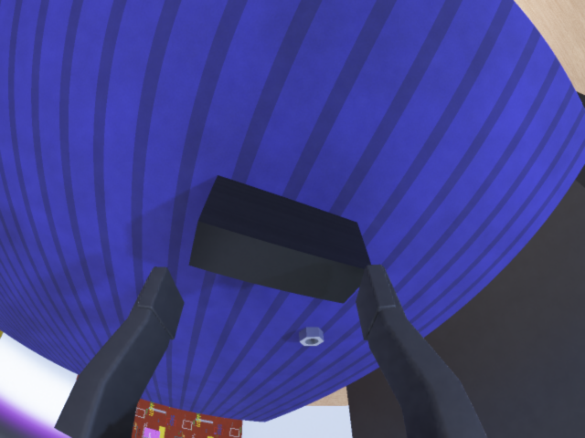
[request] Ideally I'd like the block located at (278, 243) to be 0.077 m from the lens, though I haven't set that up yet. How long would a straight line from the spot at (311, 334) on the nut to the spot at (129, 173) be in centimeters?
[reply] I get 18.6cm.
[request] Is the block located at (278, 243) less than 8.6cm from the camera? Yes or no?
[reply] No
